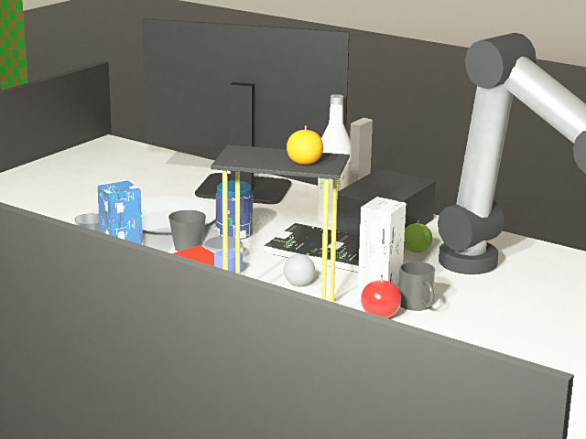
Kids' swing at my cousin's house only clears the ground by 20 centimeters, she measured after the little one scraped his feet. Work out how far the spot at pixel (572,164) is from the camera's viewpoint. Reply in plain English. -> Somewhere near 537 centimeters.
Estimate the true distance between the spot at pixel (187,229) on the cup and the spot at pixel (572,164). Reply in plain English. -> Roughly 299 centimeters in a straight line.
